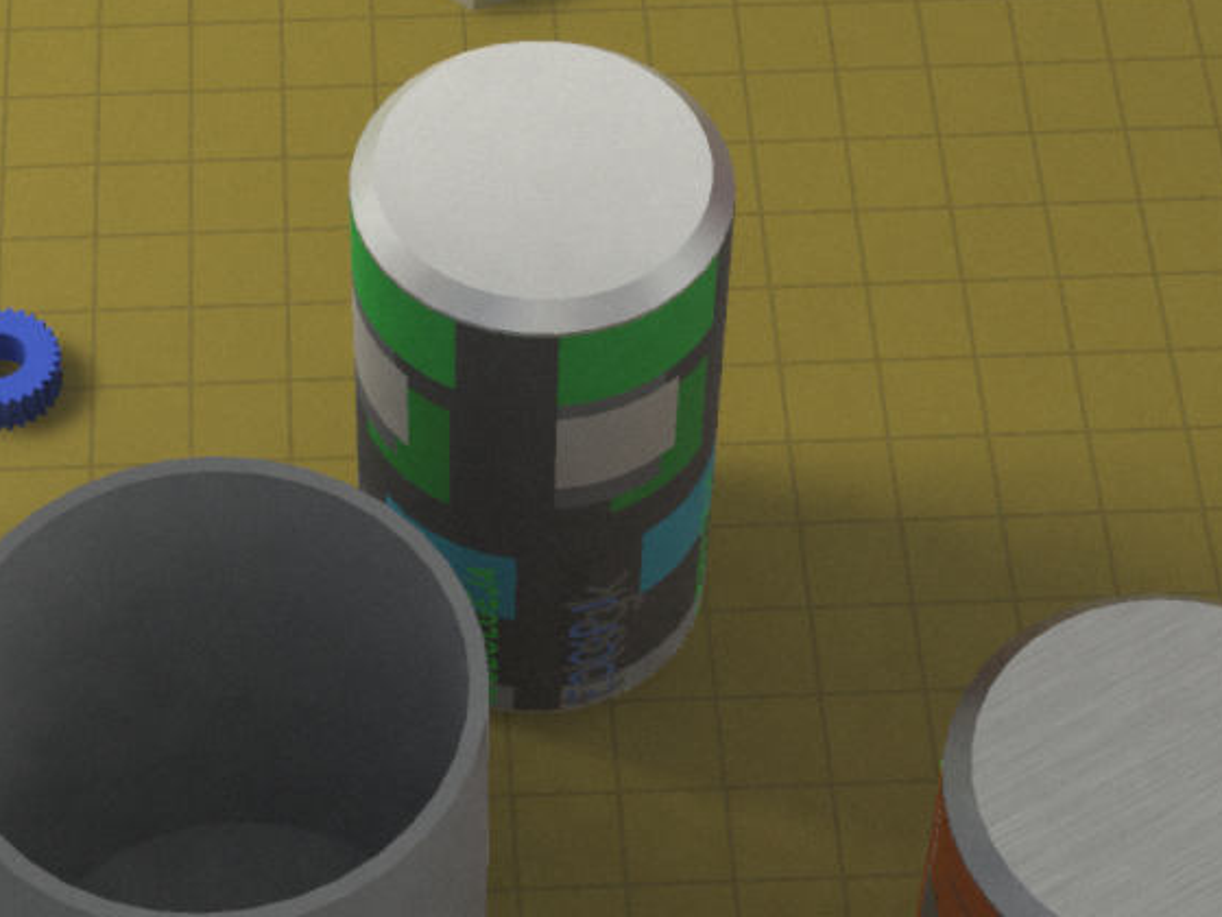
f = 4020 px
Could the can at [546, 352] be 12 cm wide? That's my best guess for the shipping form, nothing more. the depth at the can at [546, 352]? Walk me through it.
Actual span ≈ 6.4 cm
Endpoints: (356, 377), (721, 377)
Span in the image = 721 − 356 = 365 px
Distance = focal length × actual span / span in the image = 4020 × 6.4 / 365 = 70.5 cm
